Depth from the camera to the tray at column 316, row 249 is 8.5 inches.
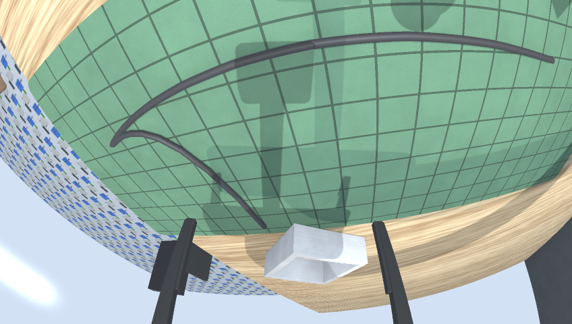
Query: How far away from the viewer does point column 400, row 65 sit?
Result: Roughly 4.2 inches.
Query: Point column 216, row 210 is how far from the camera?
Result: Roughly 8.6 inches.
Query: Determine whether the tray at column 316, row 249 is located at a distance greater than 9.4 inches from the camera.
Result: No.
